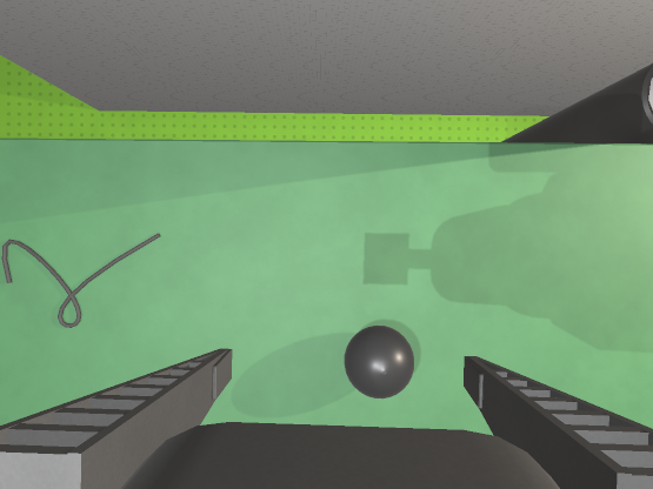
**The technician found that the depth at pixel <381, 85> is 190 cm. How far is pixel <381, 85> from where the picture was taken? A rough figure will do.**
190 cm

